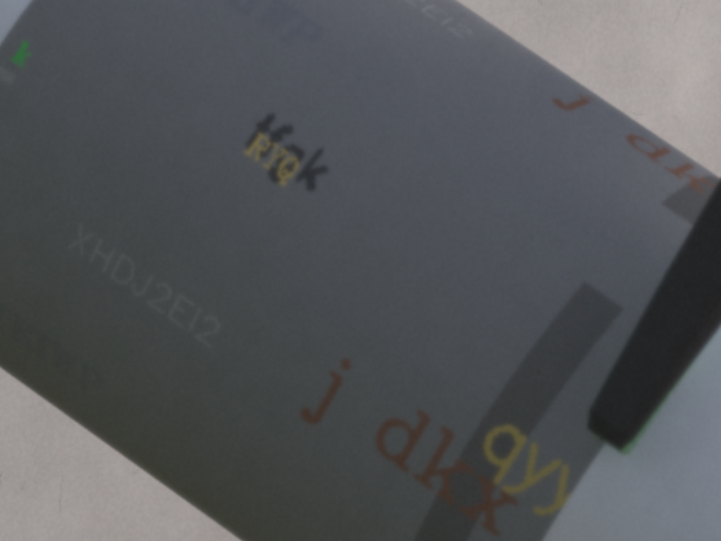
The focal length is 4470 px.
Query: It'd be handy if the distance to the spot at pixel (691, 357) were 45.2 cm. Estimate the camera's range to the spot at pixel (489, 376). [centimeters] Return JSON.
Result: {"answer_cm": 44.1}
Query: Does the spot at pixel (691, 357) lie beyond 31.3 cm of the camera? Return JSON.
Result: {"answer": true}
